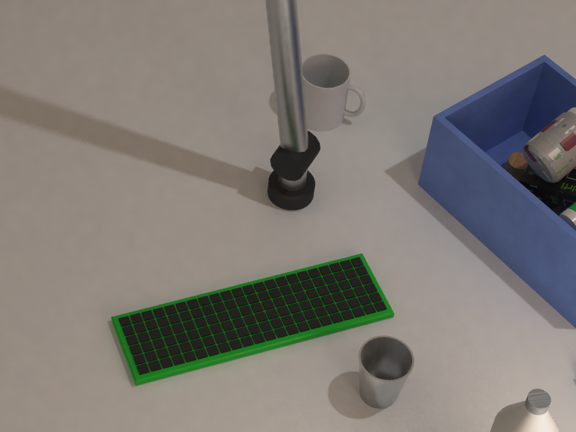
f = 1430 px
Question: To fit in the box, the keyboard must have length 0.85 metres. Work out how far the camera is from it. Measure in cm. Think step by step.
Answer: Real span ≈ 43.2 cm
Edges: (123, 351), (378, 283)
Span in the image = √((378 − 123)² + (351 − 283)²) = 264 px
Depth = focal length × real span / span in the image = 1430 × 43.2 / 264 = 234.0 cm
